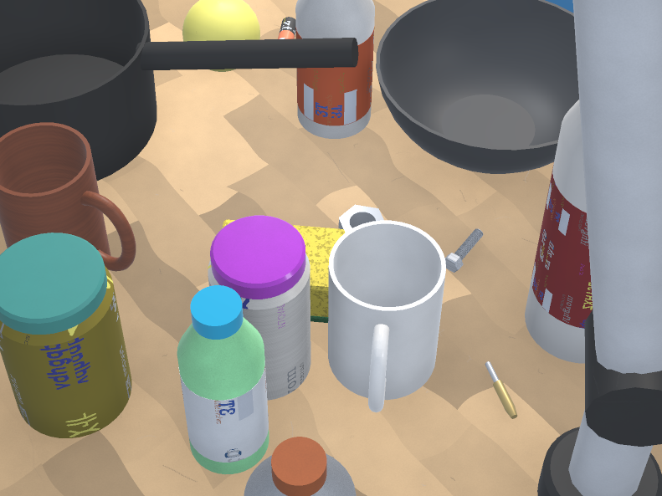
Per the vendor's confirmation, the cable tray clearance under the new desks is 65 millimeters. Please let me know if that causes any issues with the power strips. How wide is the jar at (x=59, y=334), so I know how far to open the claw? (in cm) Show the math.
Distance: about 76.0 cm
Edge pixels: (1, 352), (119, 318)
Size in pixels = sqrt((119 - 1)^2 + (352 - 318)^2) = 123 px
Focal length: about 1230 px
True size = distance * size in pixels / focal length = 76.0 * 123 / 1230 = 7.6 cm
